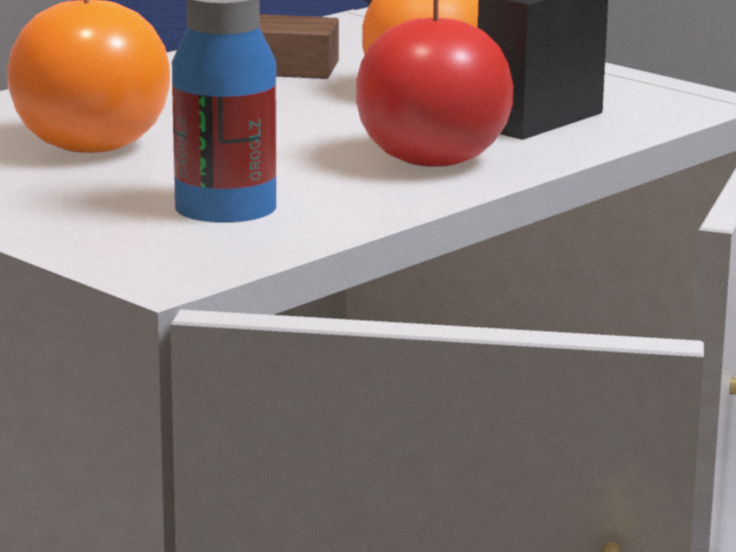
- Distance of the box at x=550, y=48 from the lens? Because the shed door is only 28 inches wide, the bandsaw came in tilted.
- approximately 41 inches
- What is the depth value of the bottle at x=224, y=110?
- approximately 36 inches
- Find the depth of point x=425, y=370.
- approximately 32 inches
